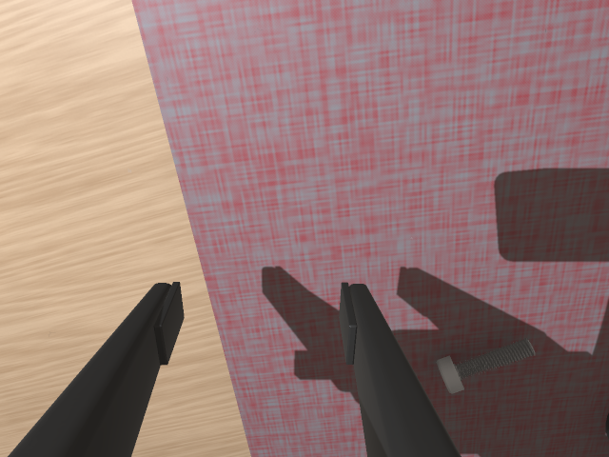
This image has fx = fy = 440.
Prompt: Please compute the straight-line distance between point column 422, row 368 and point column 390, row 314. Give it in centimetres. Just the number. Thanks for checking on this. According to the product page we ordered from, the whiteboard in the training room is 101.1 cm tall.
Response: 4.5

